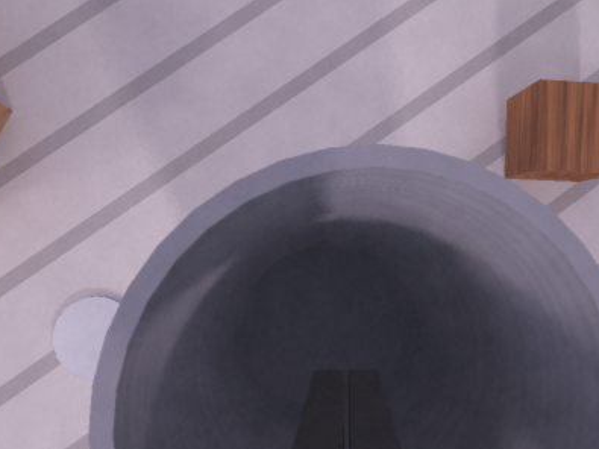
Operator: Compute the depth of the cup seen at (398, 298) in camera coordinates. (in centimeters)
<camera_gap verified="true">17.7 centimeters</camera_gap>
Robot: 17.7 centimeters
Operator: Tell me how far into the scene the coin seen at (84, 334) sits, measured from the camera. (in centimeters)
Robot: approximately 17.5 centimeters
